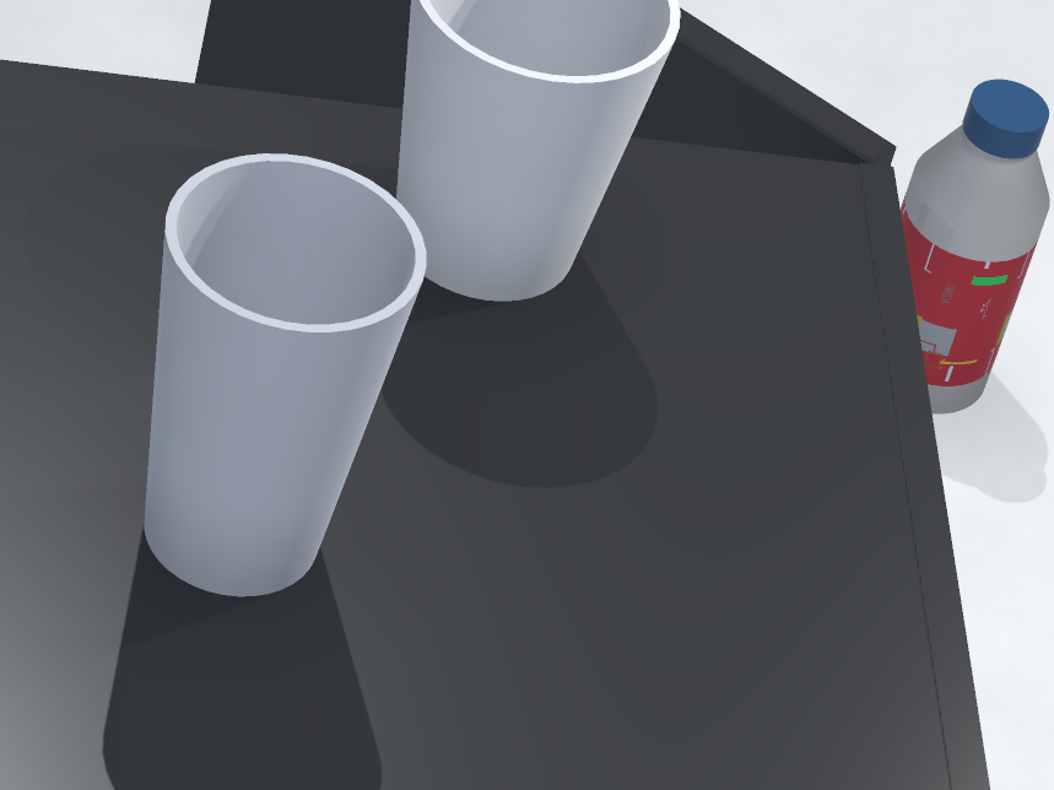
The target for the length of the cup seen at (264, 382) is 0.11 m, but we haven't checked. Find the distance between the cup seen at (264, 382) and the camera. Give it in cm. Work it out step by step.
True span: about 12.4 cm
Edges: (270, 593), (302, 156)
Span in pixels = sqrt((302 - 270)^2 + (593 - 156)^2) = 438 px
Focal length: about 4950 px
Distance from the camera = focal length * true span / span in pixels = 4950 * 12.4 / 438 = 140.1 cm
